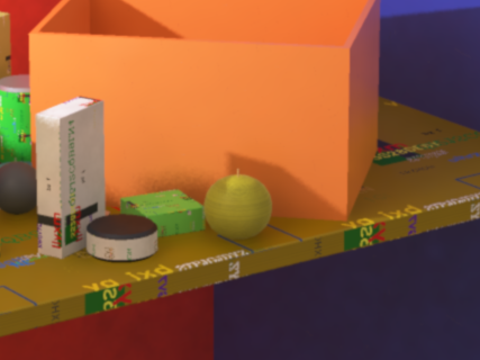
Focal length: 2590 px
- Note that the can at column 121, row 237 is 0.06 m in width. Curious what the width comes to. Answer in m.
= 0.06
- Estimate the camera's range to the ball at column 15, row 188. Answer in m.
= 2.33
